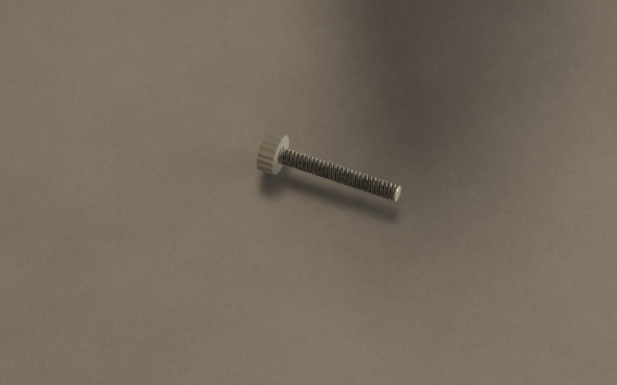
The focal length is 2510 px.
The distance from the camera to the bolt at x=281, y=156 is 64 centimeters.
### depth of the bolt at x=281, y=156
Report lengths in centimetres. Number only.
64

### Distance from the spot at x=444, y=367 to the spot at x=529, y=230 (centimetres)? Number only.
4.6

